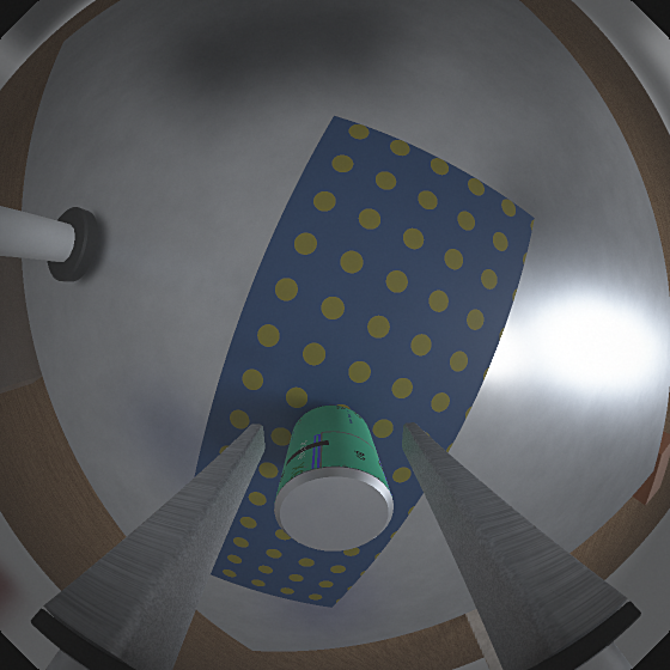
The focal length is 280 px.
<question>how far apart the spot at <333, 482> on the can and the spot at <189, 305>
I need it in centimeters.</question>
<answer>About 19.9 cm, straight-line.</answer>
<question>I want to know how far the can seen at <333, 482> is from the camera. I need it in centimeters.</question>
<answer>Roughly 13.9 cm from the viewpoint.</answer>
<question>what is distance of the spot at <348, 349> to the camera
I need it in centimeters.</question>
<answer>Around 24.3 cm.</answer>
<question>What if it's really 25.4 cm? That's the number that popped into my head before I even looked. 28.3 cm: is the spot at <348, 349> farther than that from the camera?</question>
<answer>No</answer>
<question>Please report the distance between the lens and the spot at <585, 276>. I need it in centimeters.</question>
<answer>That's 24.5 cm.</answer>
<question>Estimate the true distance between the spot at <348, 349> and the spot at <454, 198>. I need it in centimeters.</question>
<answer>The distance is about 18 cm.</answer>
